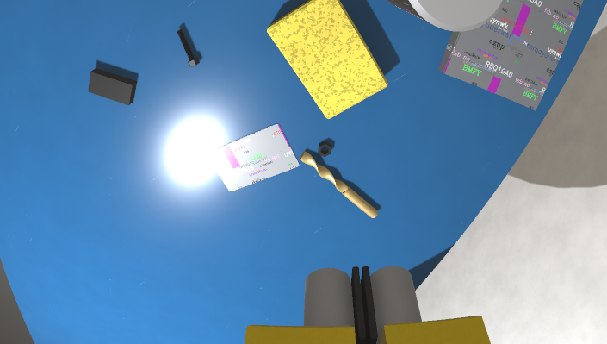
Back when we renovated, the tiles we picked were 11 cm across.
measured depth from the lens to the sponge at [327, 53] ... 28.9 cm
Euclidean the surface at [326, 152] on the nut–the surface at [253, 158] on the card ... 7.6 cm
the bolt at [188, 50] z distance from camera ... 30.3 cm
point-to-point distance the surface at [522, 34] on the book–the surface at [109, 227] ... 53.2 cm
